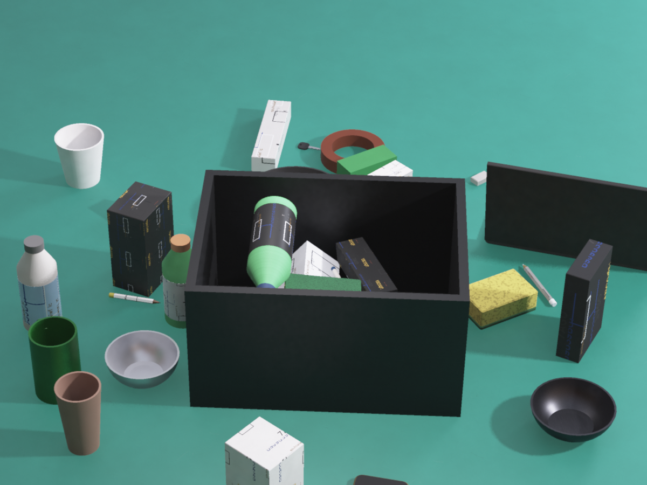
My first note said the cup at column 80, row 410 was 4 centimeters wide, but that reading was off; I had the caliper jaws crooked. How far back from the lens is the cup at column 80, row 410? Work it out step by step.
Actual span ≈ 5.6 cm
Edges: (61, 417), (100, 408)
Apparent span = √((100 − 61)² + (417 − 408)²) = 40 px
Focal length ≈ 1690 px
Depth = focal length × actual span ÷ apparent span = 1690 × 5.6 ÷ 40 = 236.6 cm
